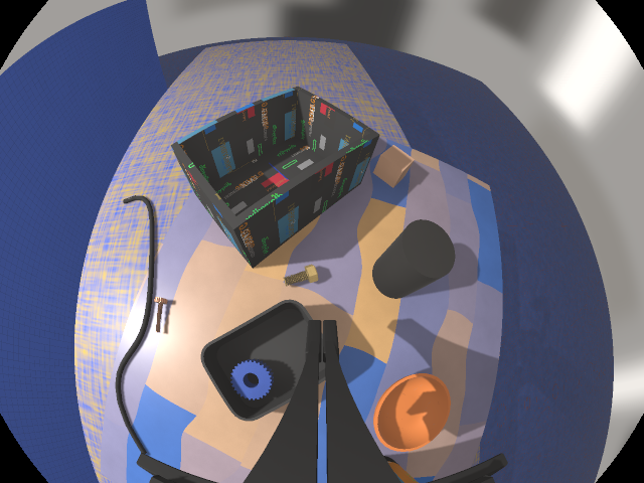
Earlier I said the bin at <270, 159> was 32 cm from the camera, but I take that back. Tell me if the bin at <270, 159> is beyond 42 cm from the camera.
no
